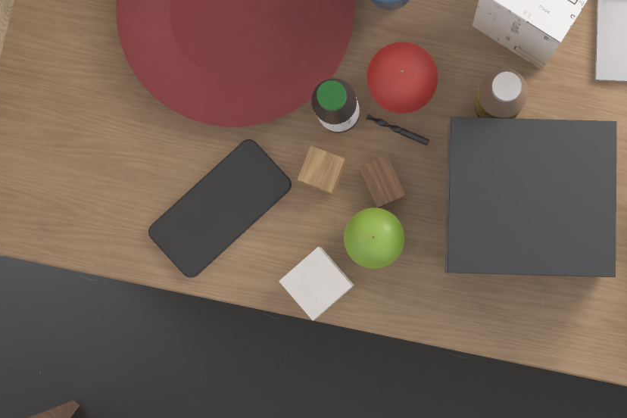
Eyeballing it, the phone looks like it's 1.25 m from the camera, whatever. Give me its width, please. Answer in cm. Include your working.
Distance from the camera ≈ 138.4 cm
Edges: (197, 183), (242, 233)
Size in pixels = √((242 - 197)² + (233 - 183)²) = 67 px
Focal length ≈ 1240 px
Physical size = distance from the camera × size in pixels / focal length = 138.4 × 67 / 1240 = 7.5 cm
